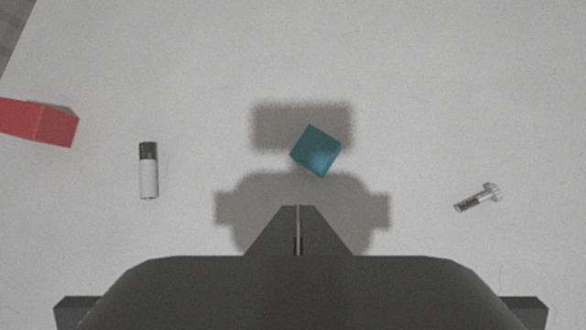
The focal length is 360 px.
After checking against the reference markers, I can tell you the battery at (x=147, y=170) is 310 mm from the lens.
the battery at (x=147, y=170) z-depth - 310 mm
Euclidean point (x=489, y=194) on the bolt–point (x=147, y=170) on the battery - 278 mm
